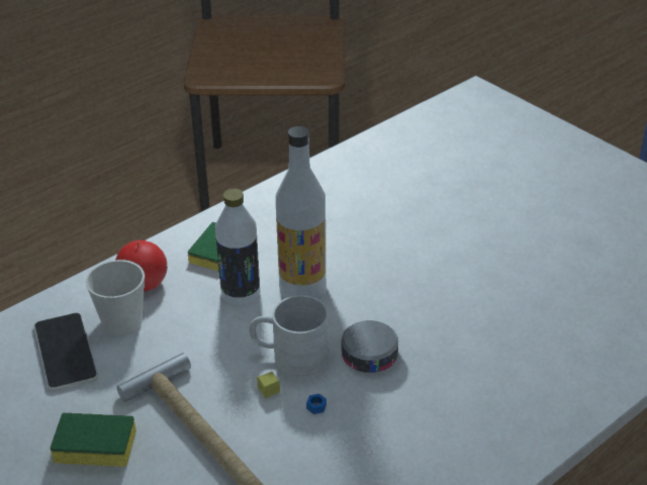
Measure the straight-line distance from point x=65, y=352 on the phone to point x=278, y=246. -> Around 1.2 feet
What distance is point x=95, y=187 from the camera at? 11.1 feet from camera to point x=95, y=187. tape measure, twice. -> 11.1 feet
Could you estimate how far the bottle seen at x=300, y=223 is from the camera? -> Around 5.4 feet
